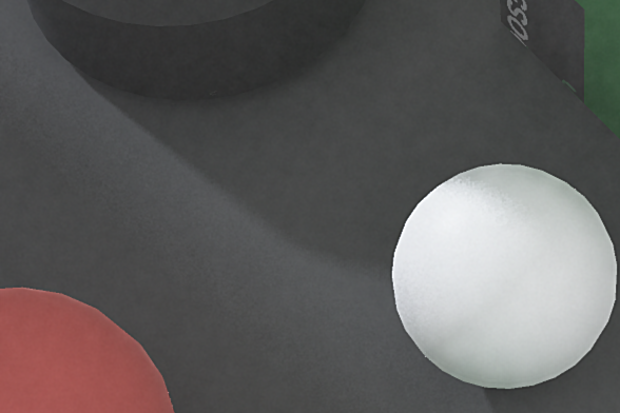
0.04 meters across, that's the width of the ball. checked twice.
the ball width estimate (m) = 0.04
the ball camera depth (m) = 0.39
